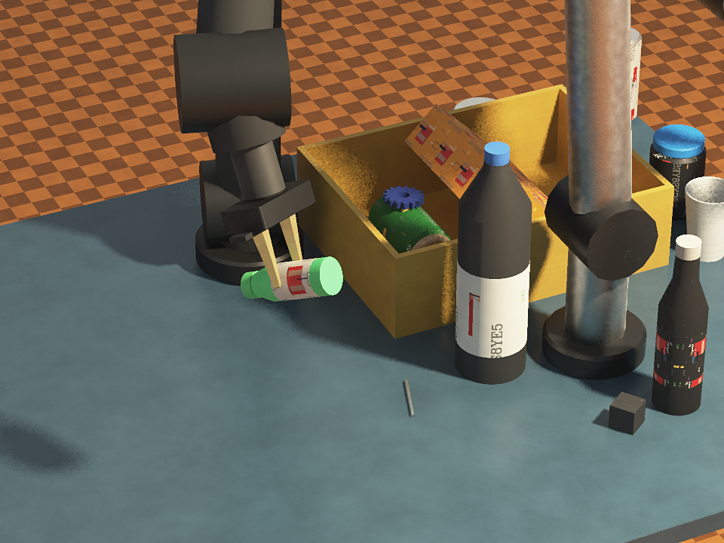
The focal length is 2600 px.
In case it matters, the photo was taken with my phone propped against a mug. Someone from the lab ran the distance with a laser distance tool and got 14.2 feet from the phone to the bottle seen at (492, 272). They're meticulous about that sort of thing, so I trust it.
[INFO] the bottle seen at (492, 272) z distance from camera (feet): 14.2
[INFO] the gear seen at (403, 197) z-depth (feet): 15.6
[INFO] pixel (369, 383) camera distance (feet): 14.6
